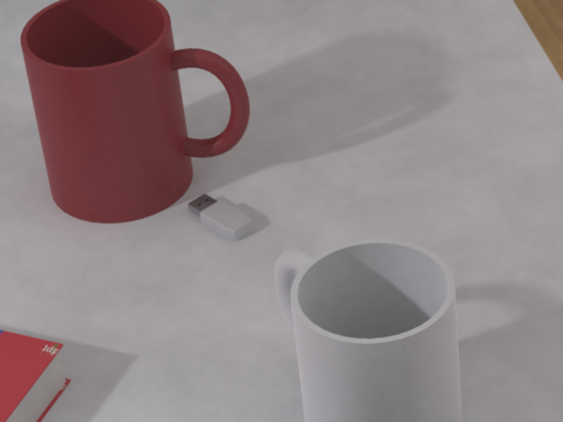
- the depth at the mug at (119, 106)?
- Seen from the camera, the mug at (119, 106) lies at a depth of 97.9 cm.
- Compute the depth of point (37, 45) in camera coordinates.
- The camera depth at point (37, 45) is 101.5 cm.
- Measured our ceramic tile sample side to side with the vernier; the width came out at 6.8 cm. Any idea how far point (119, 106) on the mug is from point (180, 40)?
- Going straight from point (119, 106) on the mug to point (180, 40) covers 18.8 cm.
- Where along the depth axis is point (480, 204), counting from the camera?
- The depth of point (480, 204) is 100.4 cm.
